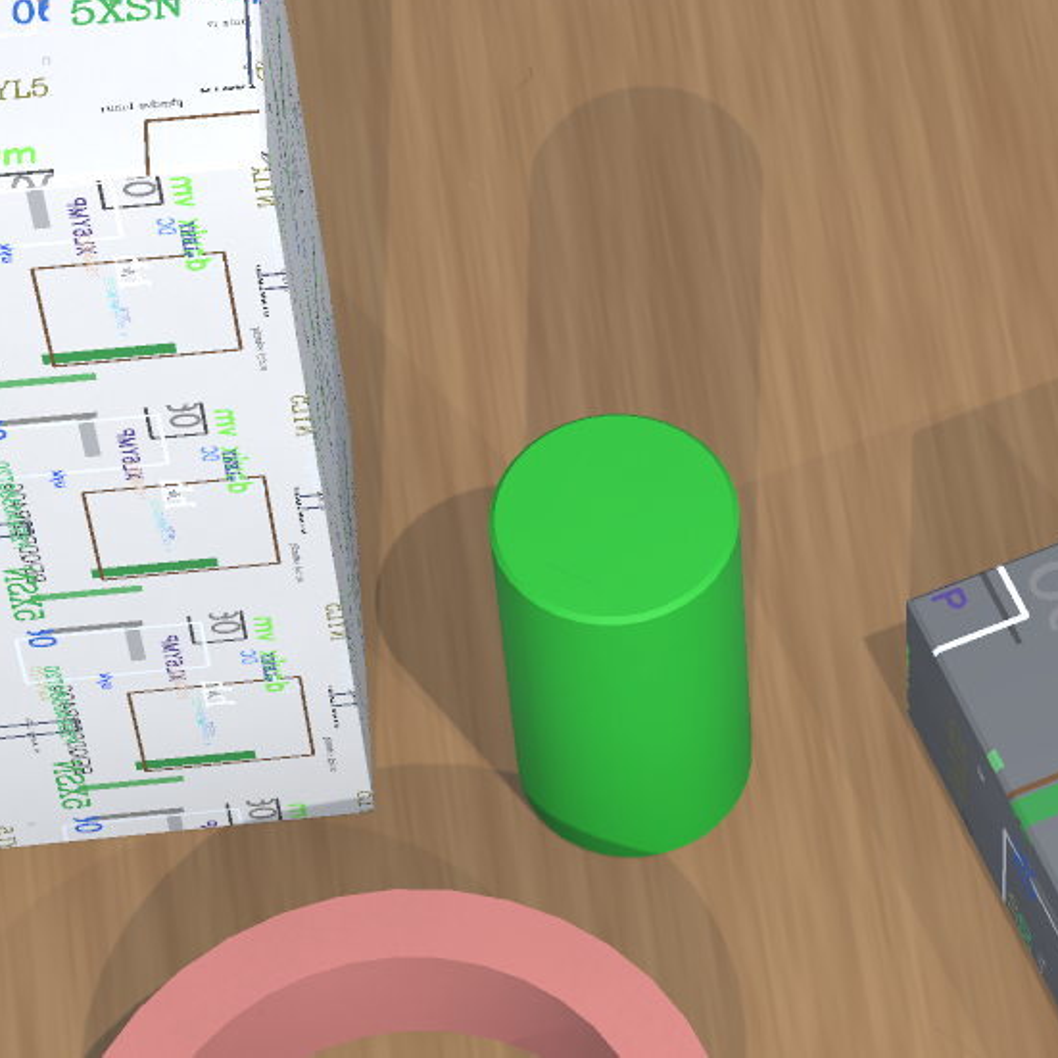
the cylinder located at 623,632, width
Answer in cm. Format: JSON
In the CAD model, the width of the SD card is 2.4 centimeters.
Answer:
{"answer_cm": 3.6}
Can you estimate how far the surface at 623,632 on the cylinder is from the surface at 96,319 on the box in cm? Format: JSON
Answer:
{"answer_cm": 10}
